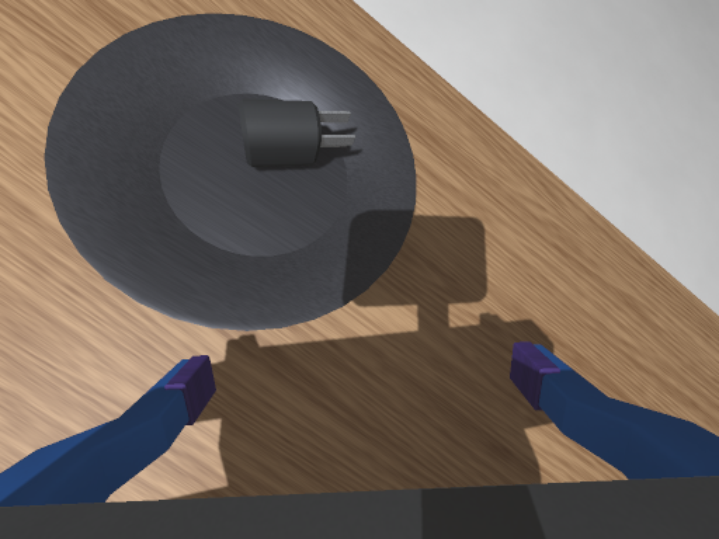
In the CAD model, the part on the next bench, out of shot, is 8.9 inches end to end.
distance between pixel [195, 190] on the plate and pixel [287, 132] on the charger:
2.1 inches
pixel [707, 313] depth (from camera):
9 inches
